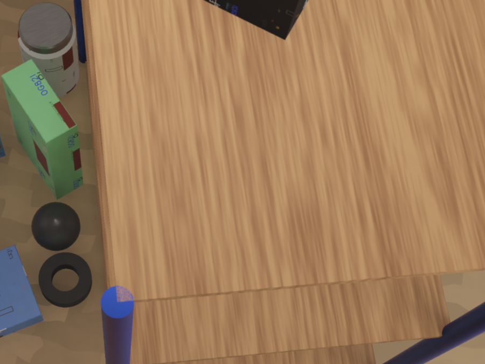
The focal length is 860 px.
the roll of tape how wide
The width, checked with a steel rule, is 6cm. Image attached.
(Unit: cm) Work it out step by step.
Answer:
Actual size ≈ 6.0 cm, as given
No estimate is needed, so the answer is 6.0 cm.
